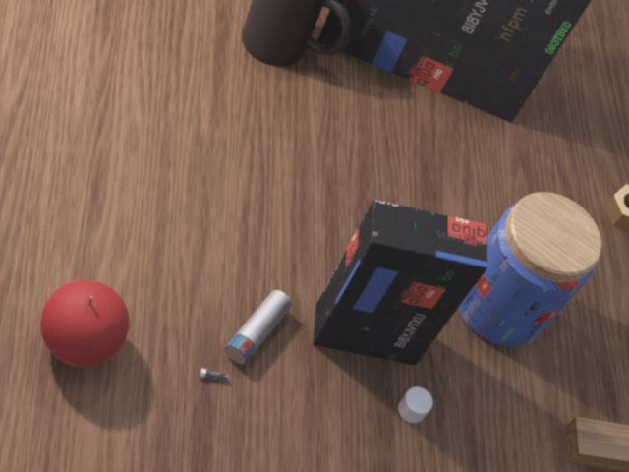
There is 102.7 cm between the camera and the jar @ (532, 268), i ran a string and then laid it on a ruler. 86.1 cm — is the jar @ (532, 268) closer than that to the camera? no
